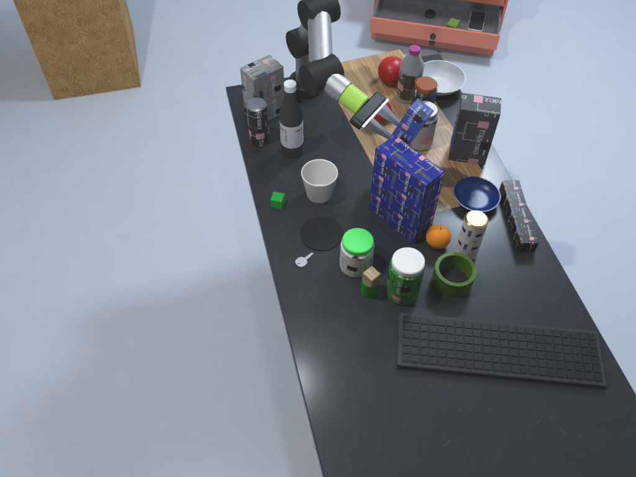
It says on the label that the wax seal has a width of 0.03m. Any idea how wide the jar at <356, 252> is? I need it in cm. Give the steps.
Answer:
Distance from the camera ≈ 144.9 cm
Endpoints: (340, 251), (373, 253)
Span in pixels = √((373 − 340)² + (253 − 251)²) = 33 px
Focal length ≈ 650 px
Real span = distance from the camera × span in pixels ÷ focal length = 144.9 × 33 ÷ 650 = 7.4 cm
